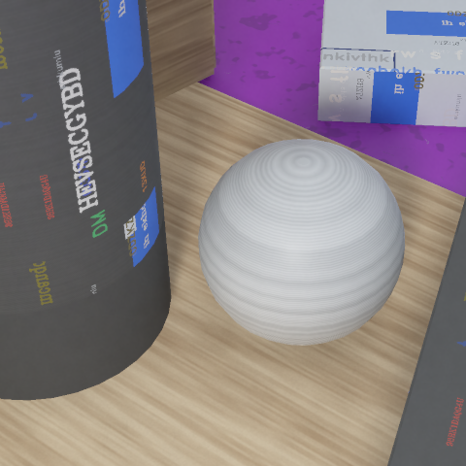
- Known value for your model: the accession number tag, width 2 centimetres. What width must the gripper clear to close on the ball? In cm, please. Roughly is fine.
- 6 centimetres.
